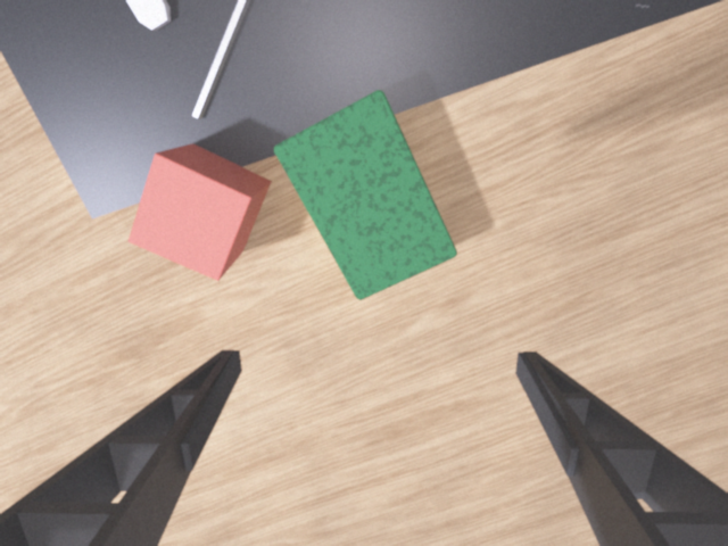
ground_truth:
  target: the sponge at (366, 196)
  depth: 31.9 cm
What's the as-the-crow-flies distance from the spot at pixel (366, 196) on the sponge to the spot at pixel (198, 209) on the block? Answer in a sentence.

I get 11.2 cm.

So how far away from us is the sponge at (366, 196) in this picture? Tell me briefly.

31.9 cm, as you mentioned.

